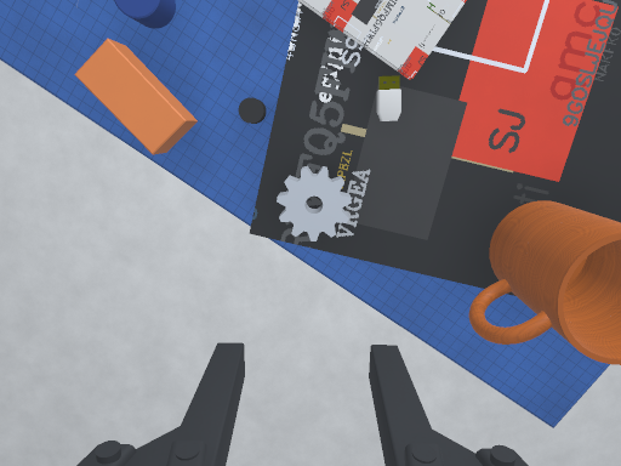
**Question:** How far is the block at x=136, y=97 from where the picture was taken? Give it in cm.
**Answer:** Approximately 32.1 centimeters

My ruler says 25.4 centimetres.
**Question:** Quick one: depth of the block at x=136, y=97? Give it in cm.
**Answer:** 25.4 centimeters

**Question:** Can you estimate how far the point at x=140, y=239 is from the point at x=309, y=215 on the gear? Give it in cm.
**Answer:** Approximately 58.6 centimeters

